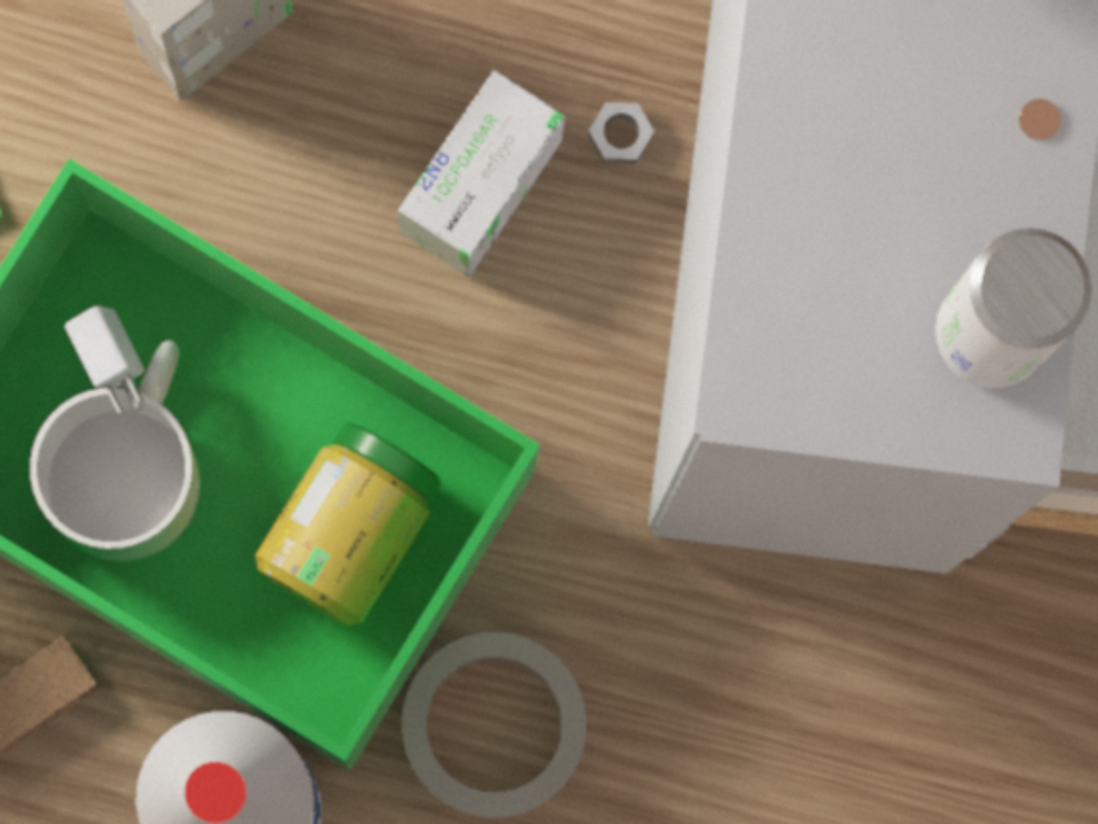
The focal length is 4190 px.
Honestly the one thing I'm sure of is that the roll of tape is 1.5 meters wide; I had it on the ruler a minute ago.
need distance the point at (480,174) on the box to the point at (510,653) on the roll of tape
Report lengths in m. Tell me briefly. Around 0.27 meters, point to point.
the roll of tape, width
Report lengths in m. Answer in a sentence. Roughly 0.1 meters. The 1.5 meters figure must have the wrong number or unit.
